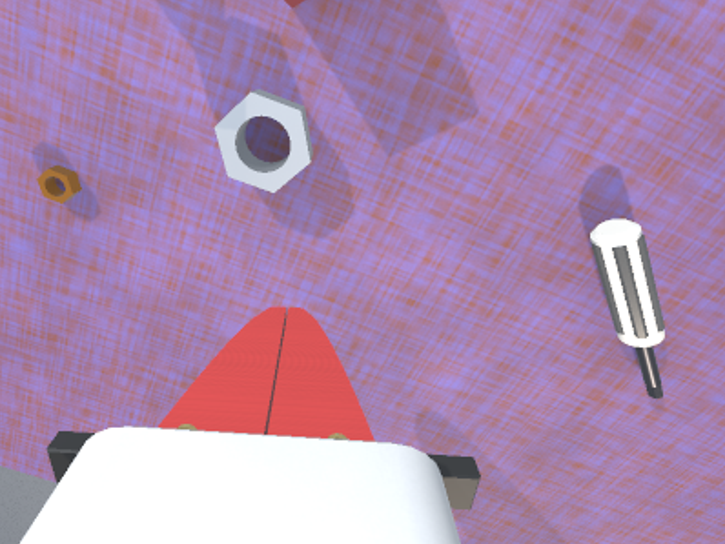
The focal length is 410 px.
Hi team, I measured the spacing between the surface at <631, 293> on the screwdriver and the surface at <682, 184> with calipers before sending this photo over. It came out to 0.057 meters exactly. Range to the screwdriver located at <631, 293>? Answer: 0.217 meters.
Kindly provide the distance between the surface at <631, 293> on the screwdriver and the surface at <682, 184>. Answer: Based on your figure, 0.057 meters.
